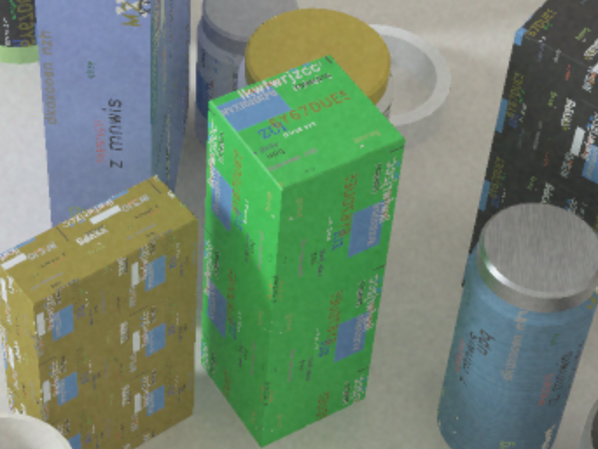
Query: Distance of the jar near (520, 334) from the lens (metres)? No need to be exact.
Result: Roughly 0.84 m.
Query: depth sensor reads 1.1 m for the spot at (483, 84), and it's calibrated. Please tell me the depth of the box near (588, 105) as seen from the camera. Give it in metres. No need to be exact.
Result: Roughly 0.84 m.
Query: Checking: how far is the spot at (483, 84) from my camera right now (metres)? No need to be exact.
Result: 1.1 m.
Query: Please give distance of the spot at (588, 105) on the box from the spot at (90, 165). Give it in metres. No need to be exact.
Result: Roughly 0.25 m.
